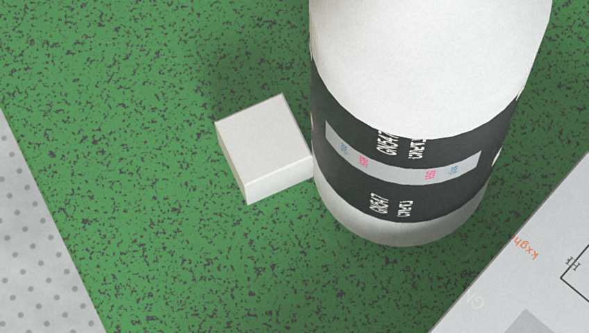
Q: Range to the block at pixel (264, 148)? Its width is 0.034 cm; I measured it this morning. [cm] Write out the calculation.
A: 0.034 cm can't be right, so I'll go by the picture.
Actual size ≈ 3.4 cm
Edges: (228, 164), (300, 132)
Size in the image = √((300 − 228)² + (164 − 132)²) = 79 px
Focal length ≈ 1560 px
Distance = focal length × actual size / size in the image = 1560 × 3.4 / 79 = 67.1 cm
